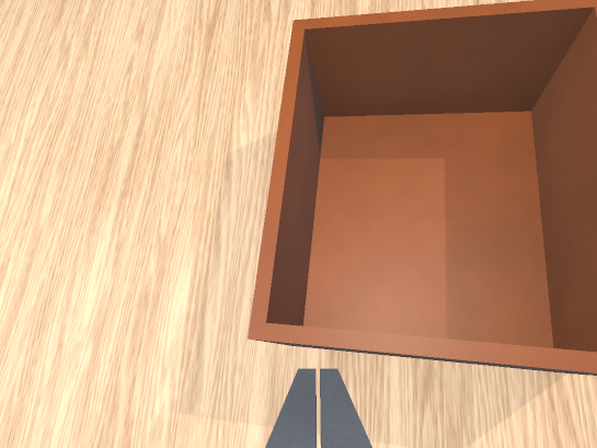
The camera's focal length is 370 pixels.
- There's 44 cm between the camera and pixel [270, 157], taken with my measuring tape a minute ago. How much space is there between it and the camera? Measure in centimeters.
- 44 cm.
